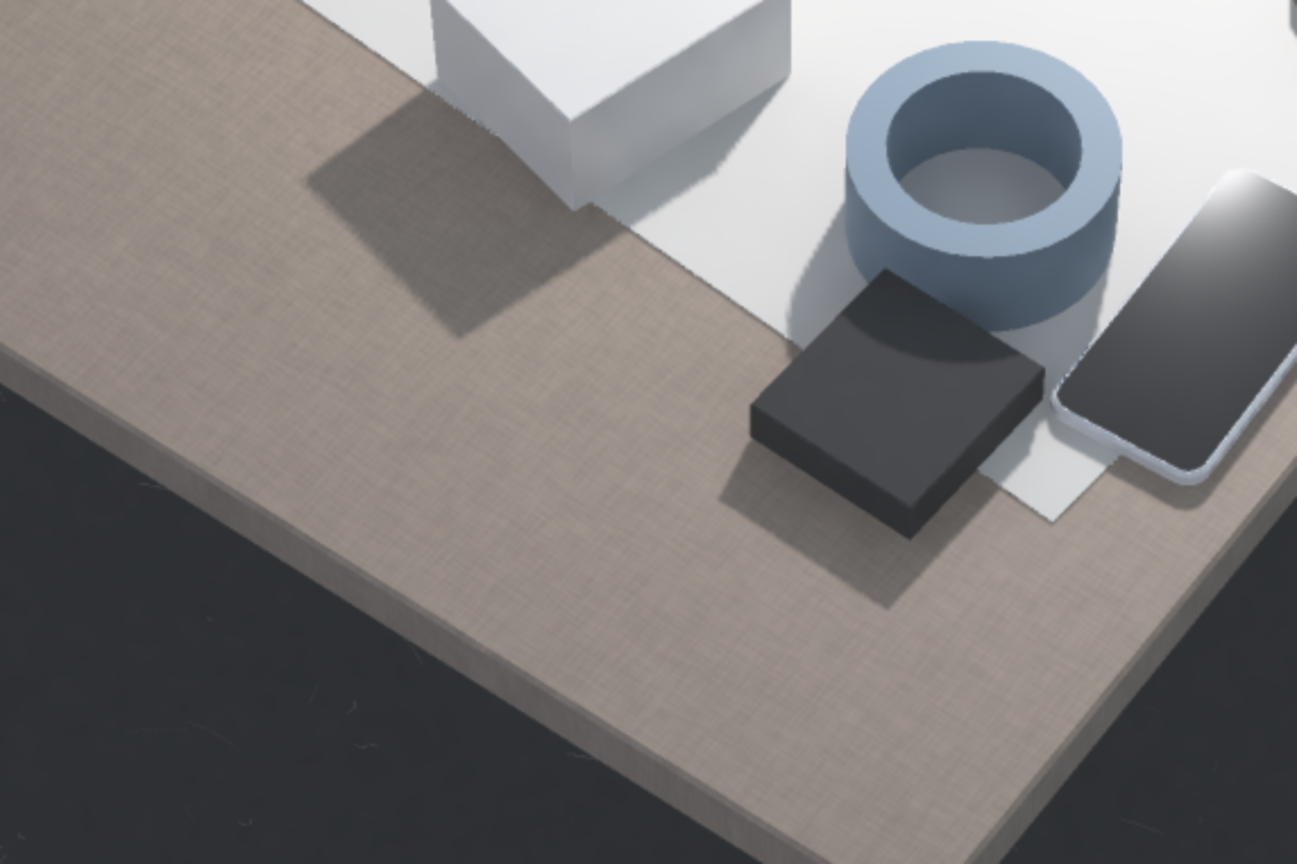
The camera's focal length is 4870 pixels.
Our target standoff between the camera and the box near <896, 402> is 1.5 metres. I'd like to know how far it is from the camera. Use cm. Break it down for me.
Physical span ~ 8.7 cm
Edges: (820, 482), (971, 322)
Span in the image = sqrt((971 - 820)**2 + (482 - 322)**2) = 220 px
Depth = focal length * physical span / span in the image = 4870 * 8.7 / 220 = 192.6 cm
